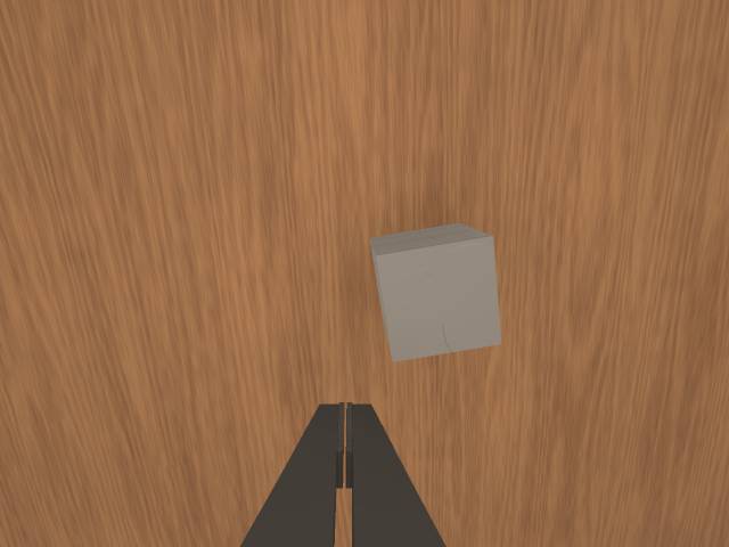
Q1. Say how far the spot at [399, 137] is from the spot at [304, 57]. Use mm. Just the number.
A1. 40

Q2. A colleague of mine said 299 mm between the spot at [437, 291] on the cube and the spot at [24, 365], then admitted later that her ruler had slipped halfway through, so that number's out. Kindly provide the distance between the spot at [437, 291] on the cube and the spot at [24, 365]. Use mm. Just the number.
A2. 158

